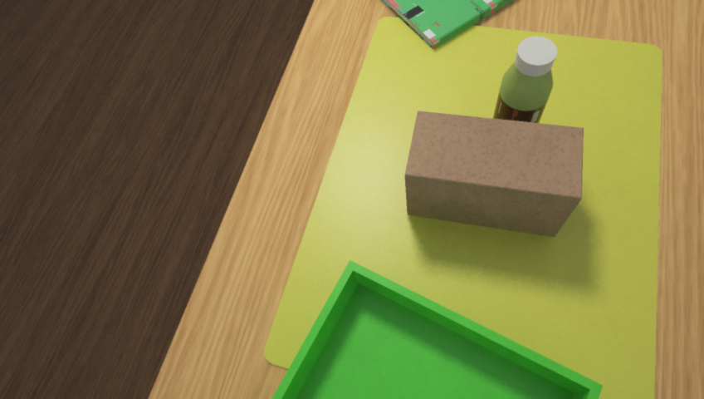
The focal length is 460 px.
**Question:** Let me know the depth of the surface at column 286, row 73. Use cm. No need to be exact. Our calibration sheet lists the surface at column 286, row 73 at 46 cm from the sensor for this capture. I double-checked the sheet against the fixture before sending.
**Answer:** 46 cm.

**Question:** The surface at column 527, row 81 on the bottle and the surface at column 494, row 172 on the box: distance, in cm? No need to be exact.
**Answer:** ~7 cm.

